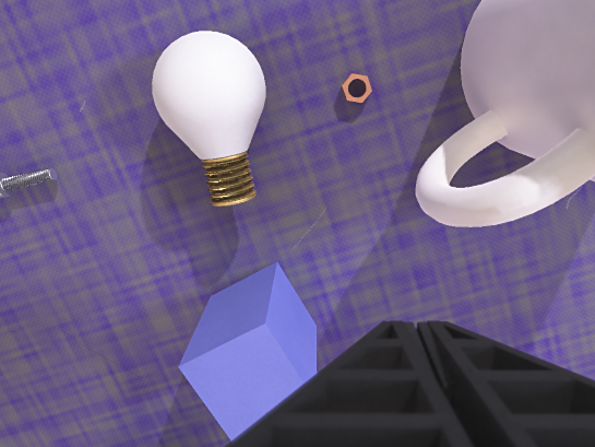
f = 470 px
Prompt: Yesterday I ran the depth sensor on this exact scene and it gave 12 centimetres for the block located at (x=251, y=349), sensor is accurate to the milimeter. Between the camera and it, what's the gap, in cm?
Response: 12 centimetres.

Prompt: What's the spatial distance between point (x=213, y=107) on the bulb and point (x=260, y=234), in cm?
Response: 5.1 centimetres.

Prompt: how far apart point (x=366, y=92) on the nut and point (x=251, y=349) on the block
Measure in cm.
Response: 7.7 centimetres.

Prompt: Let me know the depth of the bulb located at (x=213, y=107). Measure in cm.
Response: 11.3 centimetres.

